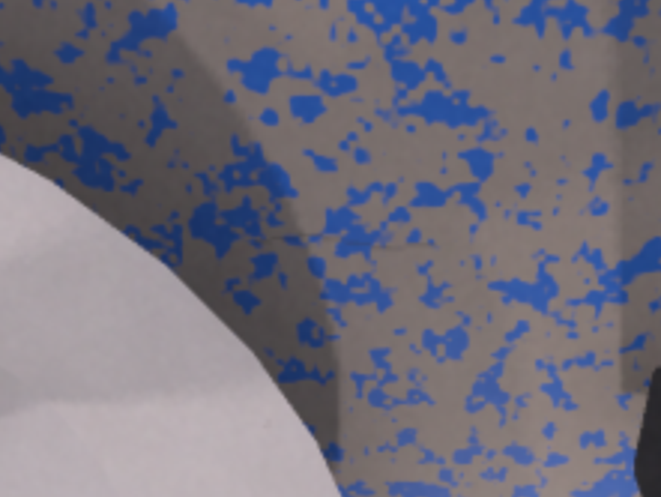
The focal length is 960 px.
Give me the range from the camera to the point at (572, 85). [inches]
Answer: It's about 3.8 inches away.
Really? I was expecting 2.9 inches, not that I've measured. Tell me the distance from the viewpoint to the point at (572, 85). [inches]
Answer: Estimated at 3.8 inches.
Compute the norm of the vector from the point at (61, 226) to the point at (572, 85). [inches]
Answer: My estimate is 2 inches.
